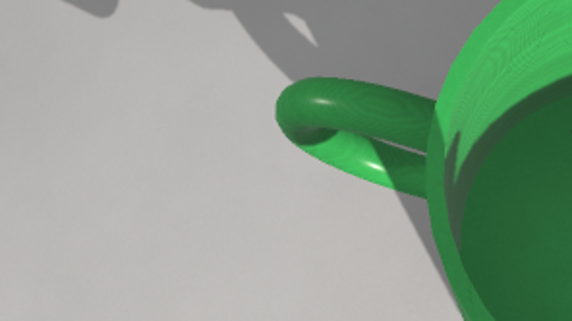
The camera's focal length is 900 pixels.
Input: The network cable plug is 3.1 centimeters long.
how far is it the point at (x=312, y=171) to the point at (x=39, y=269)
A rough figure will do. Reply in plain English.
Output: Somewhere around 7 centimeters.
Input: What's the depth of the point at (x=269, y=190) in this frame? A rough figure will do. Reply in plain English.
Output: 23 centimeters, roughly.
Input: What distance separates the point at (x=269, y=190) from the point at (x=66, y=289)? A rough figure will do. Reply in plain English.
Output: Looks like 6 centimeters.
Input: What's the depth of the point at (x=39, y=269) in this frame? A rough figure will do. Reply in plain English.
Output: That's 24 centimeters.
